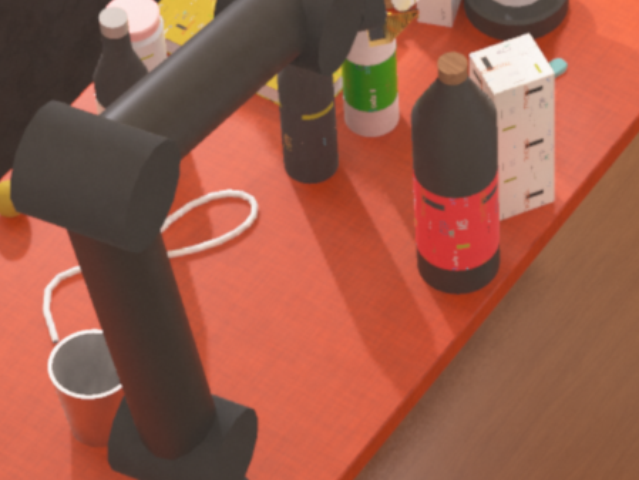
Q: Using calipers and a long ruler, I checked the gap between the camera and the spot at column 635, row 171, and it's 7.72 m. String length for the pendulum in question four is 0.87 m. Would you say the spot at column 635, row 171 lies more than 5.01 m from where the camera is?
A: Yes.
